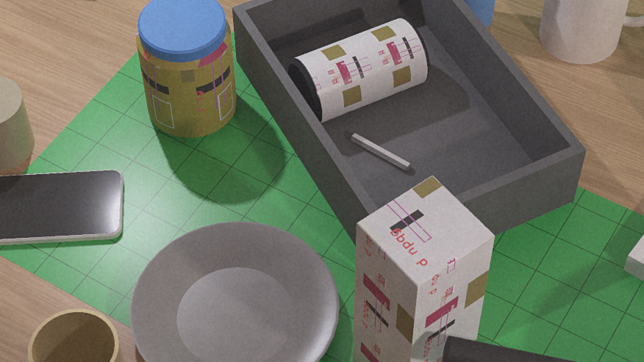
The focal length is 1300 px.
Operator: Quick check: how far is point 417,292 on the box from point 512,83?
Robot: about 35.2 cm
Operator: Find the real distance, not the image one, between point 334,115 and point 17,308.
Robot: about 34 cm
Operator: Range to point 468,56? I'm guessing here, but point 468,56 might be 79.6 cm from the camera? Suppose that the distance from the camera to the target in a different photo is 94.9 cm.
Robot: about 125.5 cm
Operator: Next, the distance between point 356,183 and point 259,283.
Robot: about 12.3 cm
